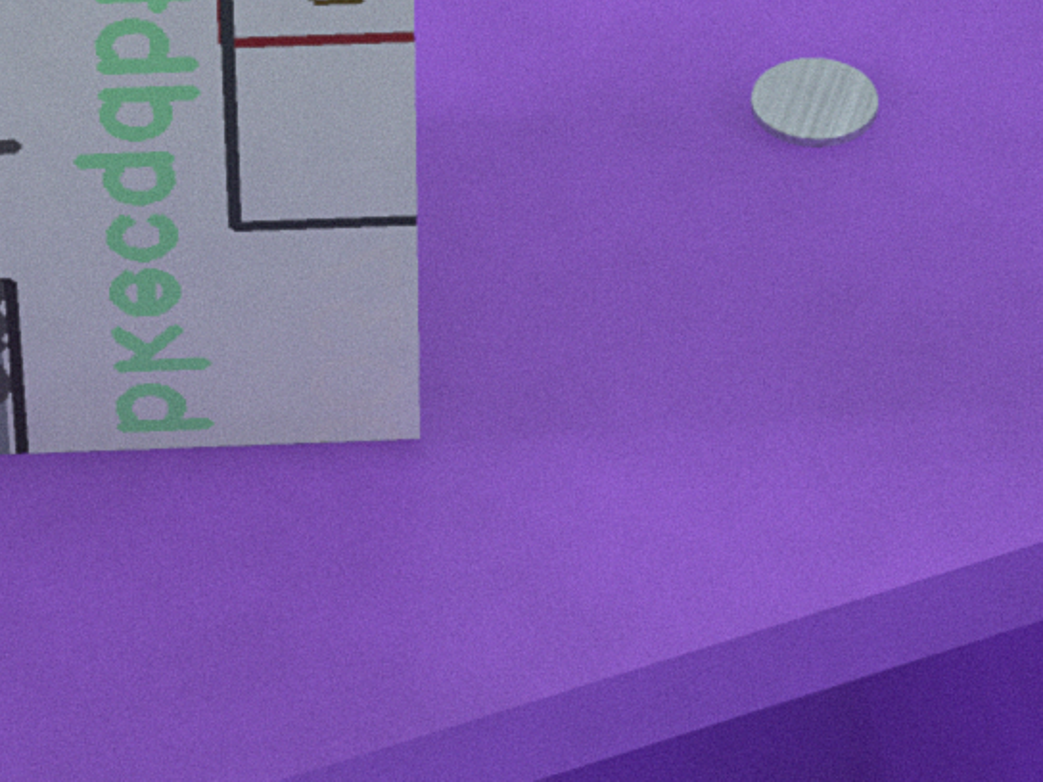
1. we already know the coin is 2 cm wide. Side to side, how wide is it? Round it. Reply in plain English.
2 cm wide.
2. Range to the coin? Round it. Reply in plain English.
The depth is 96 cm.
